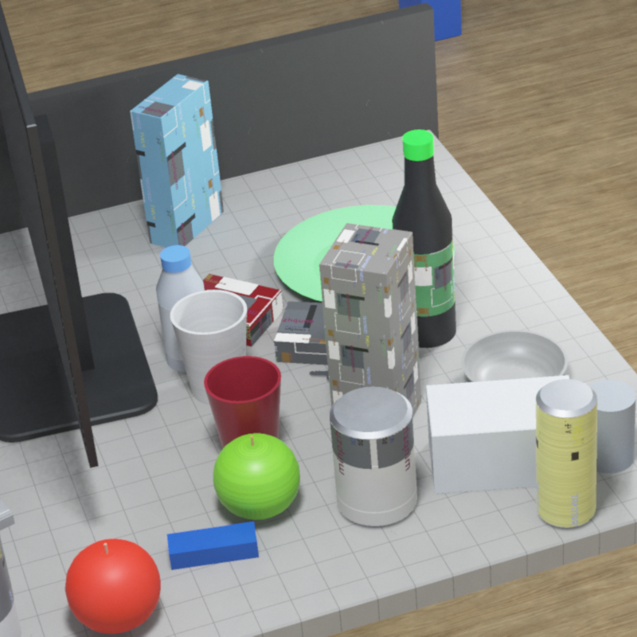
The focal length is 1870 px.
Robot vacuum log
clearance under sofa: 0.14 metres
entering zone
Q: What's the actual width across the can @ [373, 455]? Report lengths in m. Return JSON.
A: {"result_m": 0.07}
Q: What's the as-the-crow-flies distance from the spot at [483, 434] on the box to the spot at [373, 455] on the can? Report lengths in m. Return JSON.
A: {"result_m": 0.11}
